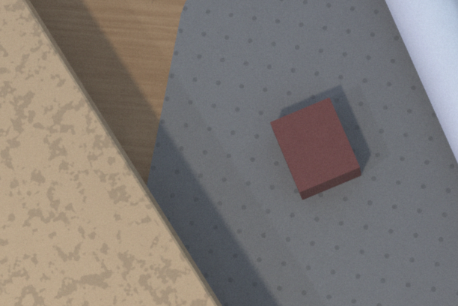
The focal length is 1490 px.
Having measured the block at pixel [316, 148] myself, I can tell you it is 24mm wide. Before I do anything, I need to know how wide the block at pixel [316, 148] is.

24mm

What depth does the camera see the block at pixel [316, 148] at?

approximately 551mm

